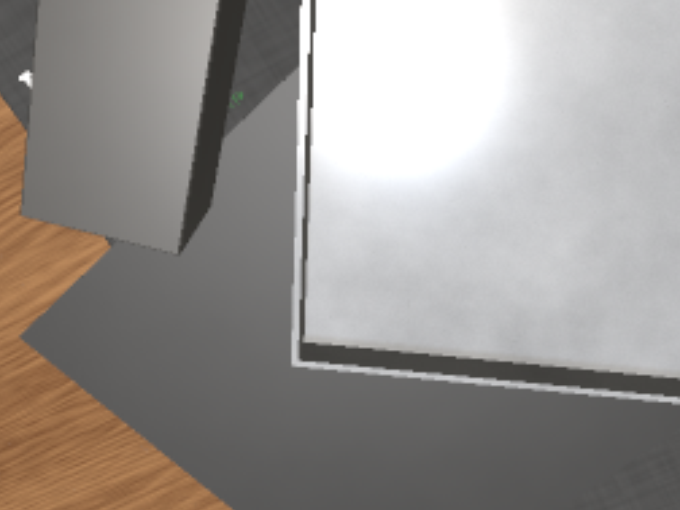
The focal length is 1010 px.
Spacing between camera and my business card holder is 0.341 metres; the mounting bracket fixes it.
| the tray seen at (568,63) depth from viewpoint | 0.396 metres |
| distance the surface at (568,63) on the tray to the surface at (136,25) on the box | 0.164 metres |
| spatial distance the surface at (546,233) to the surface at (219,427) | 0.185 metres |
